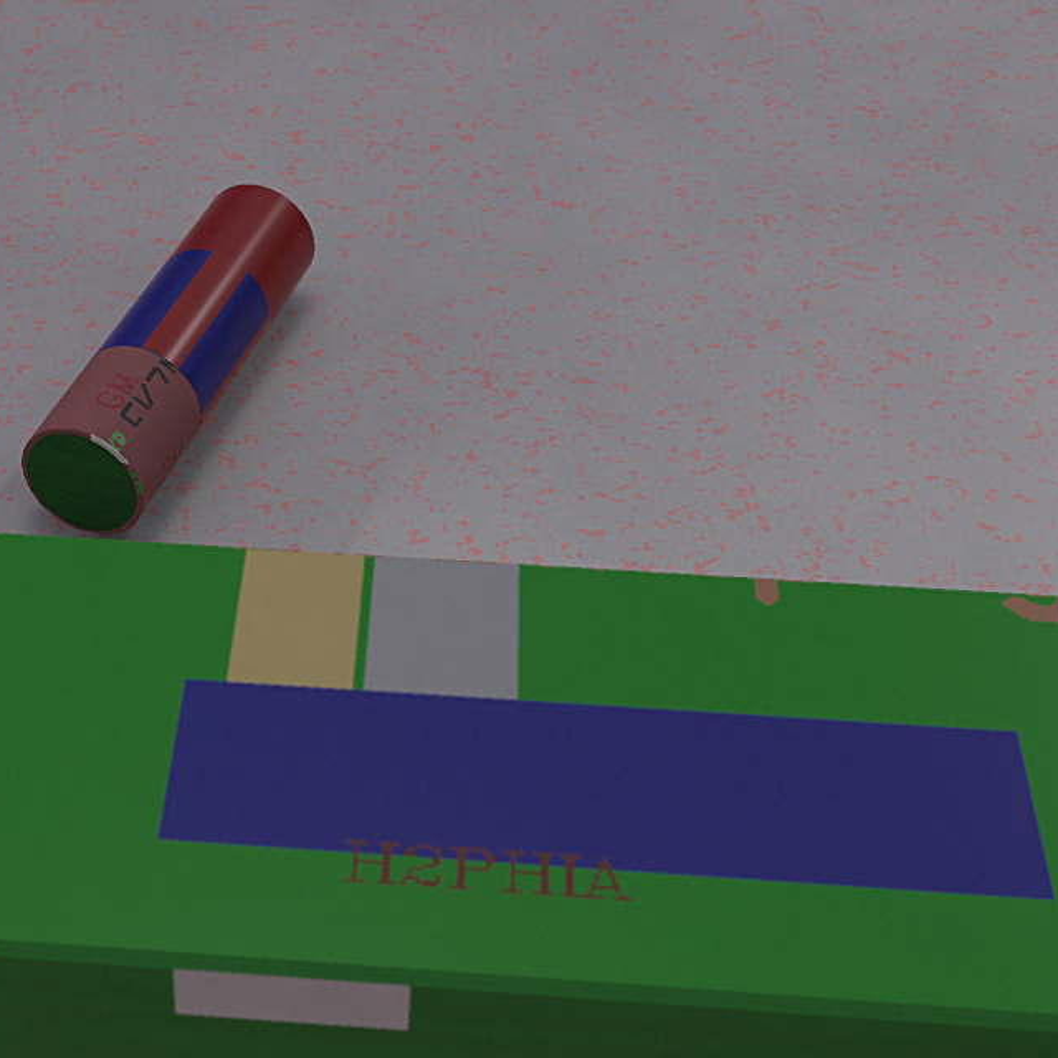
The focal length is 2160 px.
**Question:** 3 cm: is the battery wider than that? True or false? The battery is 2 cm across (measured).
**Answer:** false

